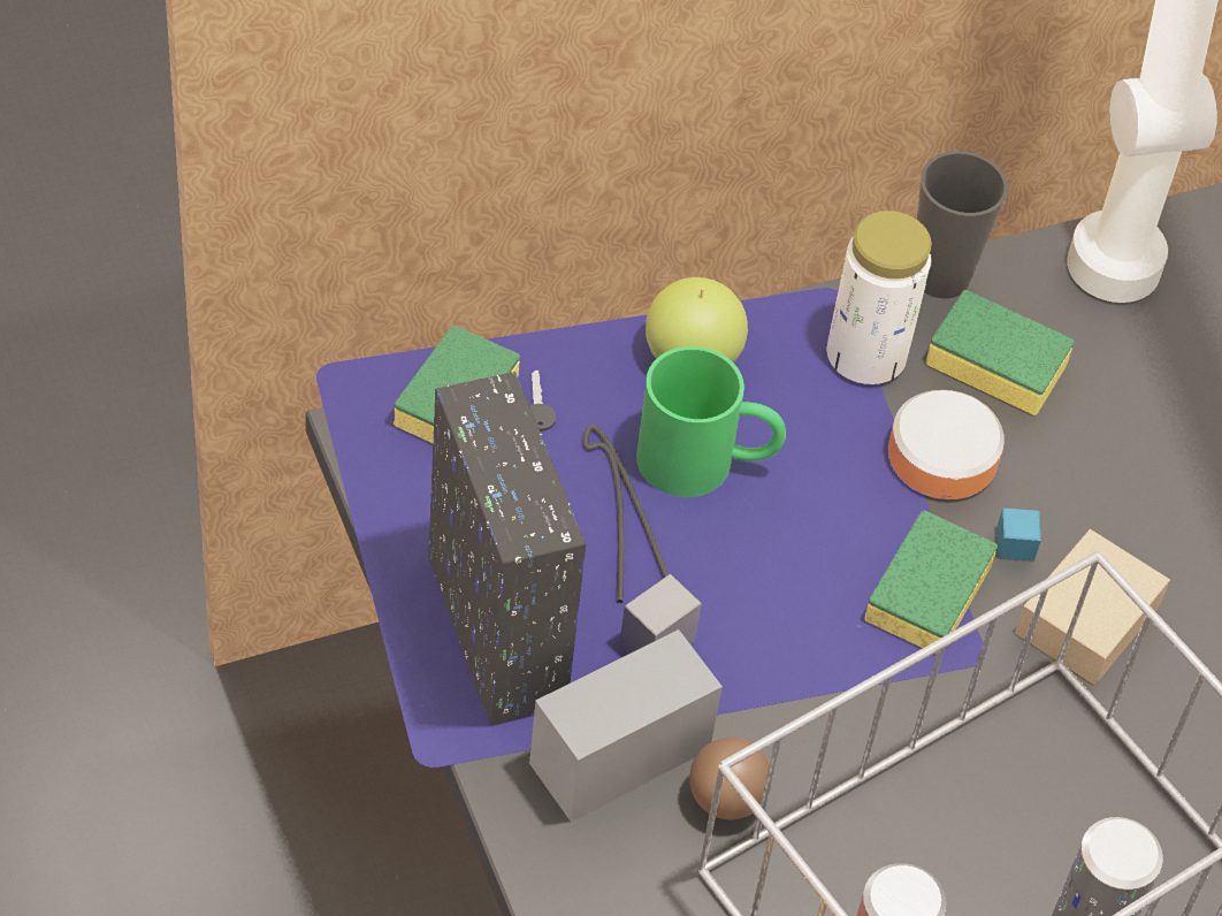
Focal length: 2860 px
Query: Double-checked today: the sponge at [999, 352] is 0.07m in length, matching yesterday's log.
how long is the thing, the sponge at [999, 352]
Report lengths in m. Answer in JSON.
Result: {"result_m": 0.07}
